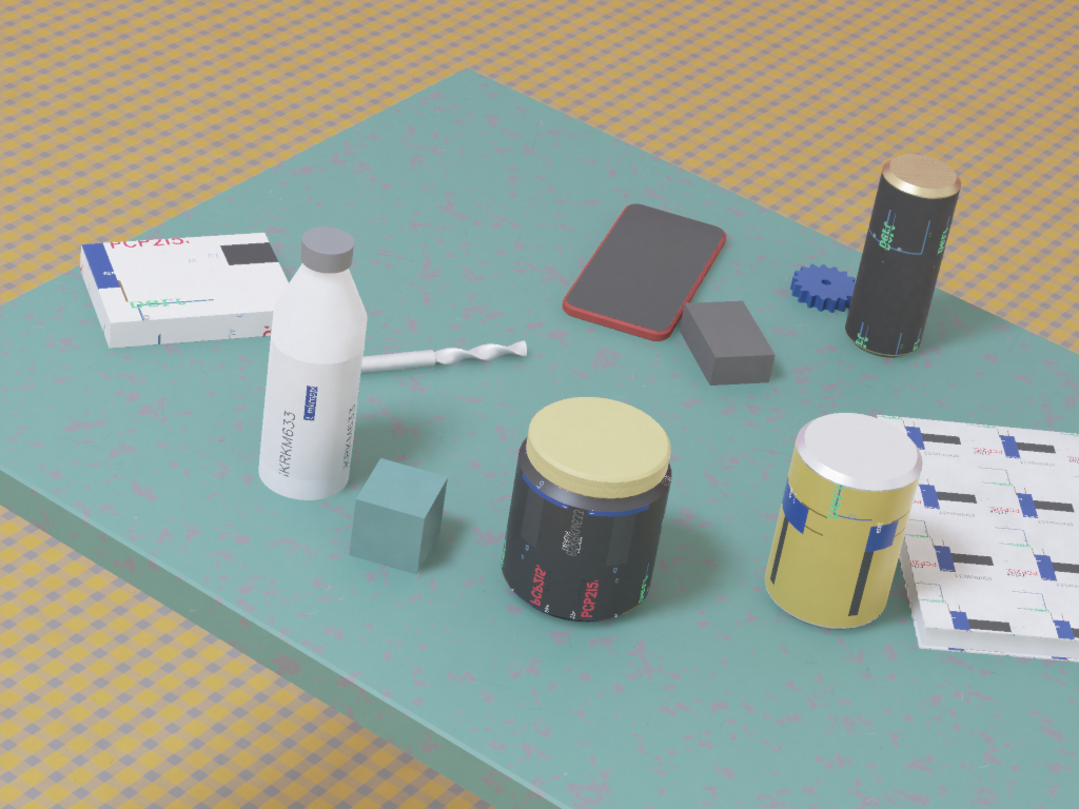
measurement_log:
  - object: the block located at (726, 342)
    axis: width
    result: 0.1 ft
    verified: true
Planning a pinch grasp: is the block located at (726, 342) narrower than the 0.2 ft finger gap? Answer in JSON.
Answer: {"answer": true}
